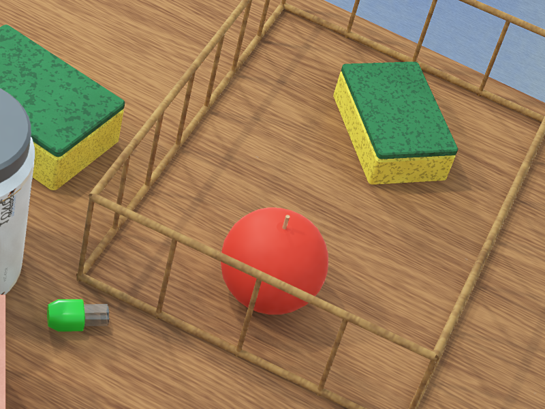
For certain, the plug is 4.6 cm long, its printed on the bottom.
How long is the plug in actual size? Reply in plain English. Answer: No need to estimate: it's 4.6 cm.
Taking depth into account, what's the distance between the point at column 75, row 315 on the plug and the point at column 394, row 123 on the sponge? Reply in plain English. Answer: Straight line: 34.7 cm.
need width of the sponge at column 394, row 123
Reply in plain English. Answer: 8.2 cm
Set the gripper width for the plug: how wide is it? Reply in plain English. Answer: 2.3 cm wide.
